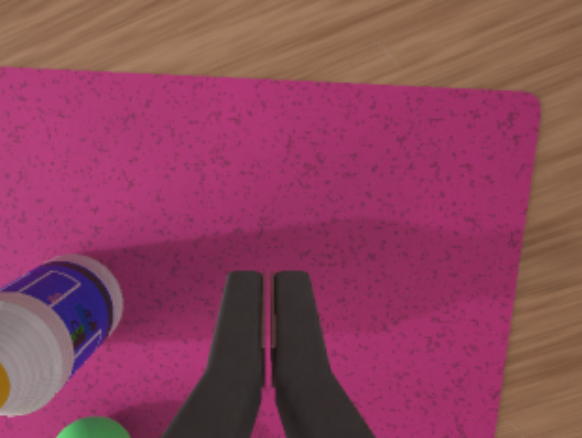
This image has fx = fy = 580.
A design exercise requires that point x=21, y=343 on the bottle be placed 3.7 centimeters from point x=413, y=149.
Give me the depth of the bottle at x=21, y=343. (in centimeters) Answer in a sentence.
The range from the camera to the bottle at x=21, y=343 is 23.9 centimeters.
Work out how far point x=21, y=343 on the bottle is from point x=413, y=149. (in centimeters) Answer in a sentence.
The vector from point x=21, y=343 on the bottle to point x=413, y=149 has a length of 20.7 centimeters.
